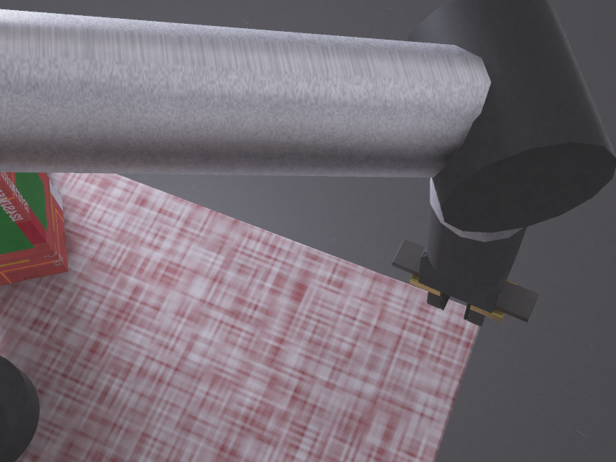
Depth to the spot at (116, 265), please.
64.1 centimetres

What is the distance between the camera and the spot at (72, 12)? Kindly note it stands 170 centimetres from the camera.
170 centimetres

